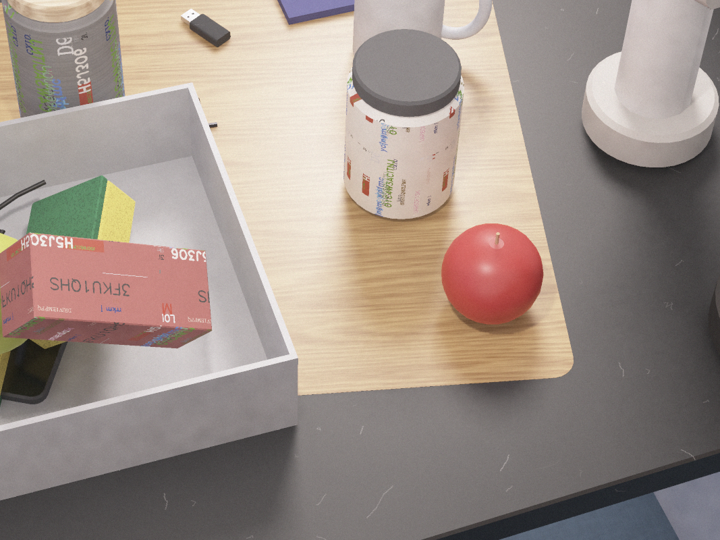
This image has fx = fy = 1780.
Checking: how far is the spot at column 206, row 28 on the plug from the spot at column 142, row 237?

approximately 8.7 inches

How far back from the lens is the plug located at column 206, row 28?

approximately 56.1 inches

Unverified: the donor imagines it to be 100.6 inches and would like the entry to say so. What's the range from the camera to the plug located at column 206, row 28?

approximately 56.1 inches

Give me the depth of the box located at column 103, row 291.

approximately 43.4 inches

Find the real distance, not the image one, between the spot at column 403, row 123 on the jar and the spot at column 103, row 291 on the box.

approximately 10.1 inches

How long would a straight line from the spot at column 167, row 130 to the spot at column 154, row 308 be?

approximately 9.1 inches

